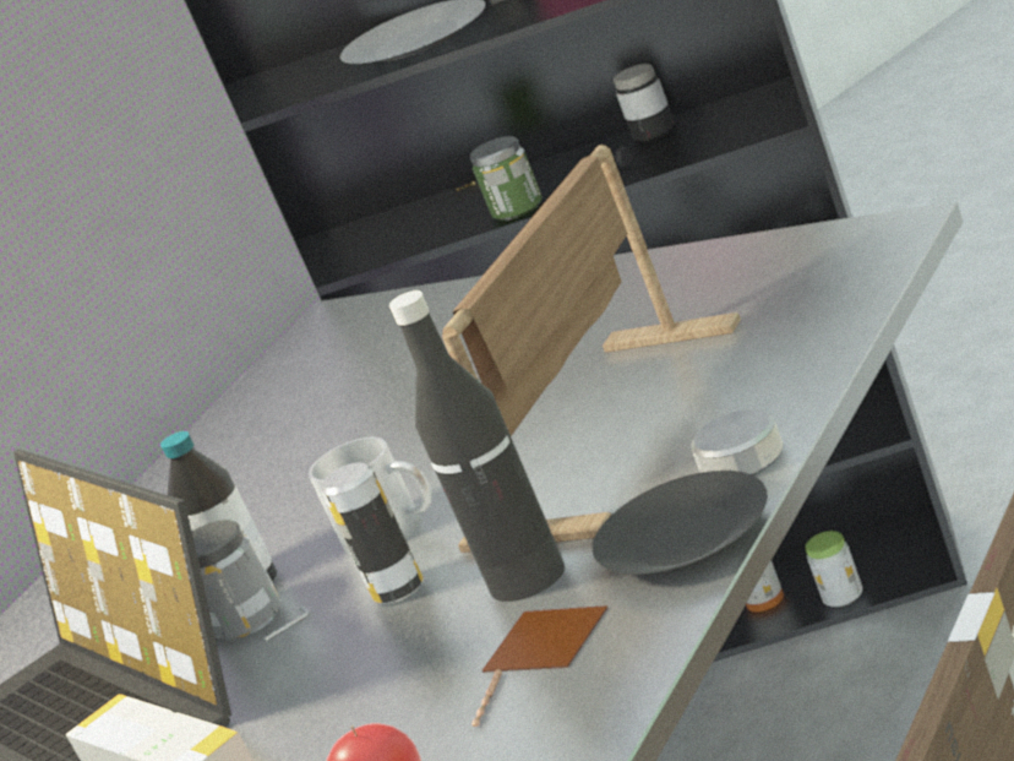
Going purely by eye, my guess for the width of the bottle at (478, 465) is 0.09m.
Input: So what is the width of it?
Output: 0.07m
